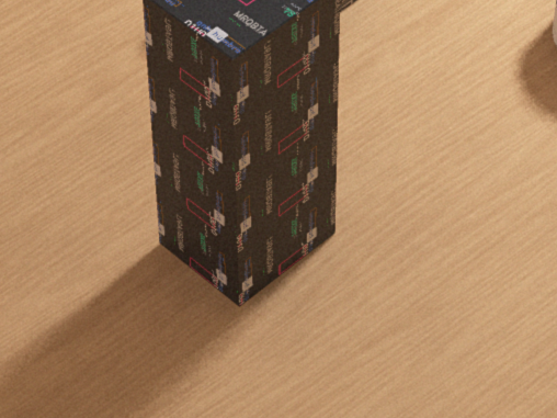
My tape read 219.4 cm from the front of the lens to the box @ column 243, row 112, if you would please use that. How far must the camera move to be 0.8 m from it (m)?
1.394
